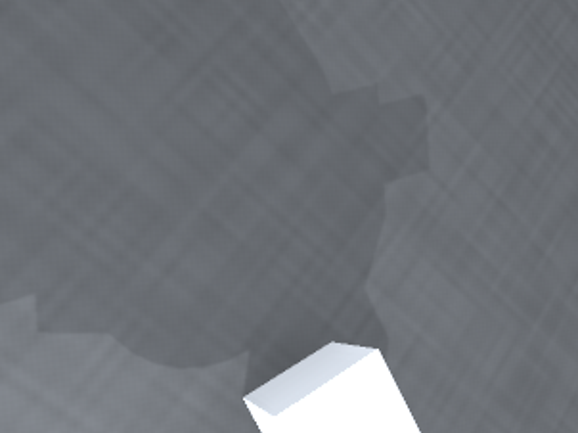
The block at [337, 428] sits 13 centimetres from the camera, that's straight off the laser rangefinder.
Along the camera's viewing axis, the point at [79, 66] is 15 centimetres out.
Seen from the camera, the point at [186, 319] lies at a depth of 15 centimetres.
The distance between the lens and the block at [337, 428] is 13 centimetres.
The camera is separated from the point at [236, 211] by 16 centimetres.
